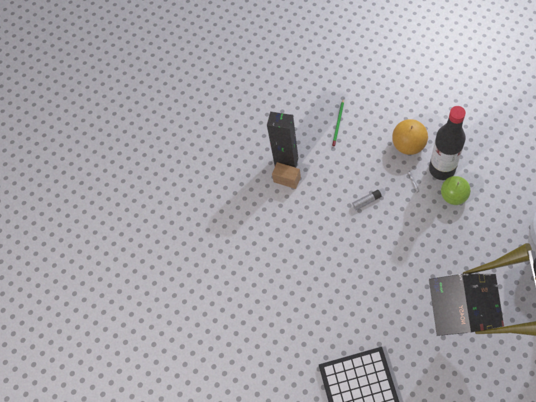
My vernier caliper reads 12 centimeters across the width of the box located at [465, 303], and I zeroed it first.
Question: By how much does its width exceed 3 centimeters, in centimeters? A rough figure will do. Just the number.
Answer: 9

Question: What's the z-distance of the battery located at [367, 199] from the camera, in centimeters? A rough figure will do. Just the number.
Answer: 185

